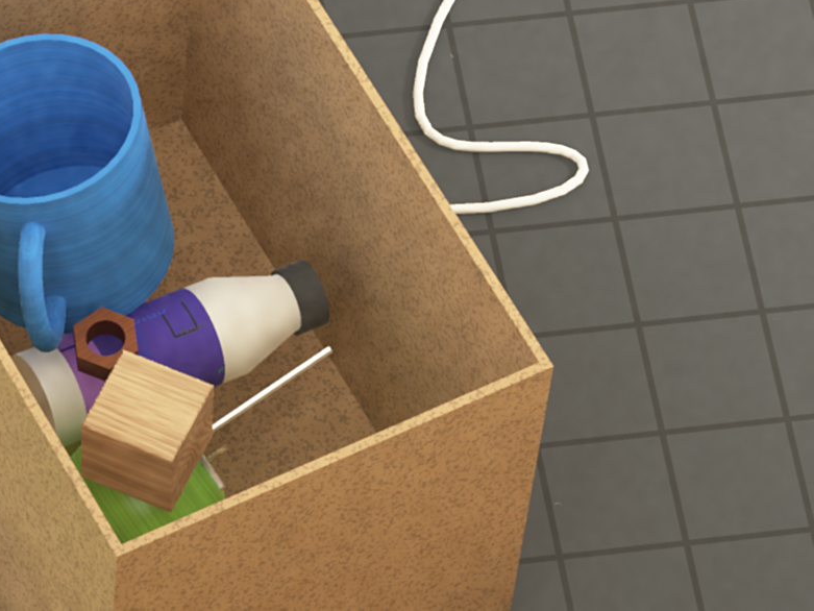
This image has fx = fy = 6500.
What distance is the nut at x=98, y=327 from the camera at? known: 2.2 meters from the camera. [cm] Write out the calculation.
Depth = 220.0 cm (given)
No estimate is needed, so the answer is 220.0 cm.
